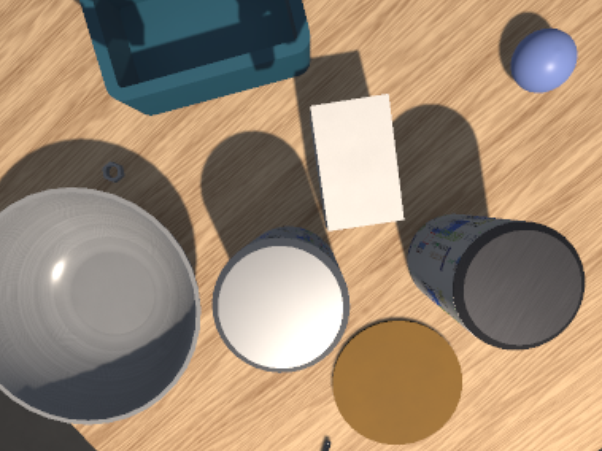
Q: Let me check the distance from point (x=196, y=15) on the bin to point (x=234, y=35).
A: 0.03 m
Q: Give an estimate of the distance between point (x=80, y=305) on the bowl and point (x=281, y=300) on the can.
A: 0.194 m
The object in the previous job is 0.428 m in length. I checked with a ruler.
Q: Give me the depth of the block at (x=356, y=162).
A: 0.29 m
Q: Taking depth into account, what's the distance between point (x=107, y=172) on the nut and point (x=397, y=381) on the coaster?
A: 0.268 m
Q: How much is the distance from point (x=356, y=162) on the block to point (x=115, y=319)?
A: 0.217 m
